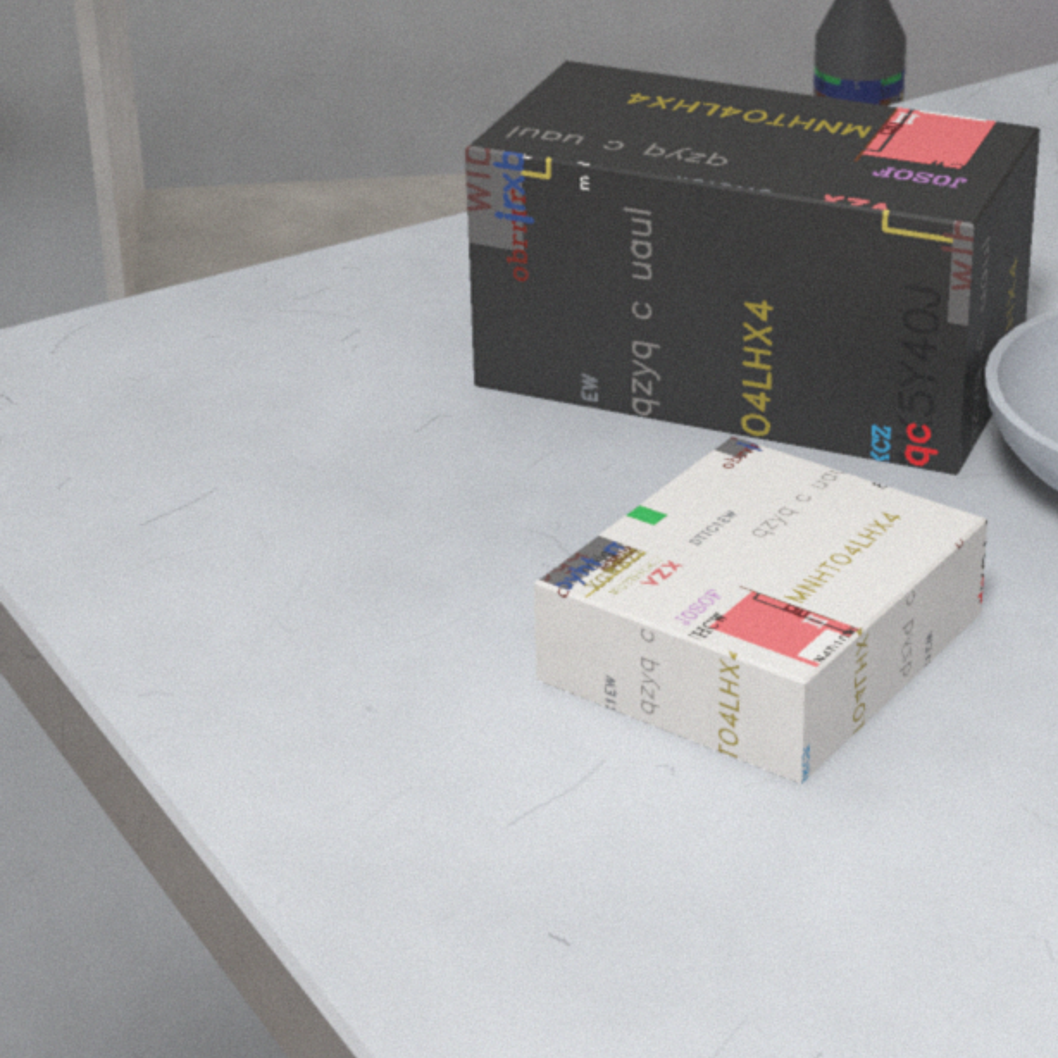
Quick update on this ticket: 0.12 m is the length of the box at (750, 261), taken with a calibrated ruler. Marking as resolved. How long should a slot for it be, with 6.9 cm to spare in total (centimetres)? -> 18.9 cm.
